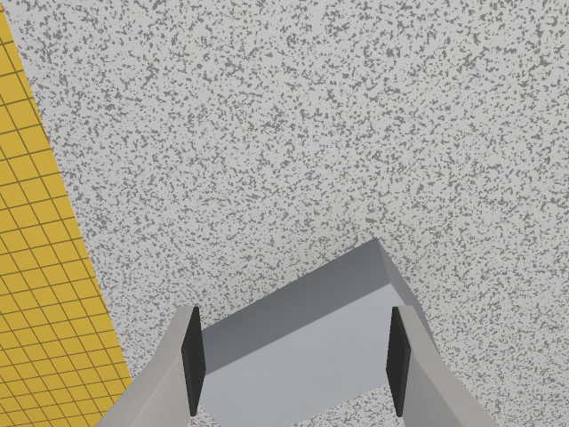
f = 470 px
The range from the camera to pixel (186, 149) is 18 centimetres.
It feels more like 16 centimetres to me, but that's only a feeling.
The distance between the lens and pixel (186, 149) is 18 centimetres.
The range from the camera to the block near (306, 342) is 17.6 centimetres.
